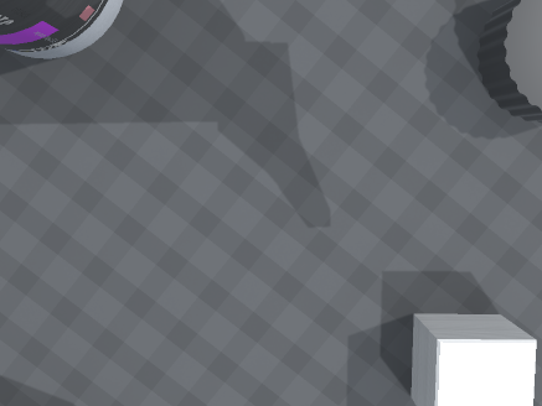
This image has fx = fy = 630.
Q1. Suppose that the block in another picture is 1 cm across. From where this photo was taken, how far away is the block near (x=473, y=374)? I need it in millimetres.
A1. Estimated at 178 mm.

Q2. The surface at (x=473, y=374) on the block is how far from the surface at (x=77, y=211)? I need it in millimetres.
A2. Close to 128 mm.

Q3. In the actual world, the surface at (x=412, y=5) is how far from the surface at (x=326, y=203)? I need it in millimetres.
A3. It's about 67 mm.

